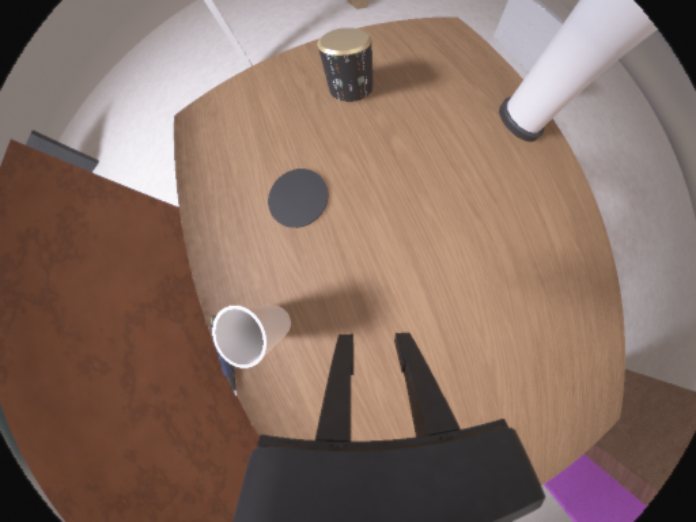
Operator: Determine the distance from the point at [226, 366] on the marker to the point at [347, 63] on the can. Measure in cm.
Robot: Approximately 45.9 cm.
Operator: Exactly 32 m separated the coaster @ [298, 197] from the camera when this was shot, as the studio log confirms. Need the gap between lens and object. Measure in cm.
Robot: Roughly 32.3 cm. The 32 m figure must have the wrong number or unit.
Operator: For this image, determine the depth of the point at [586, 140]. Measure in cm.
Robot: Approximately 87.7 cm.
